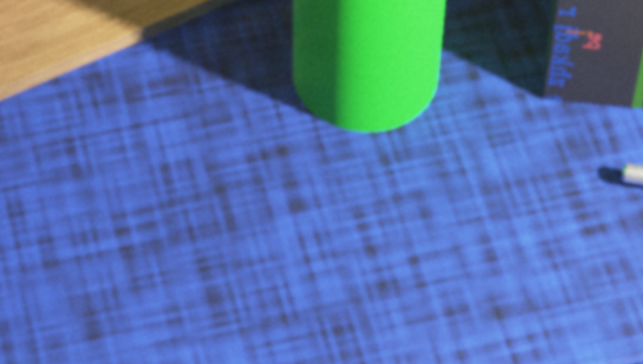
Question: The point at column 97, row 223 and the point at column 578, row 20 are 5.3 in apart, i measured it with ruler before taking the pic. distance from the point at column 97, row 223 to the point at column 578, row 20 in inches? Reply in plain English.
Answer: 5.3 in

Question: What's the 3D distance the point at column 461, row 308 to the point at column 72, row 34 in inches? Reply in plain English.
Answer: It comes to 5.2 in.

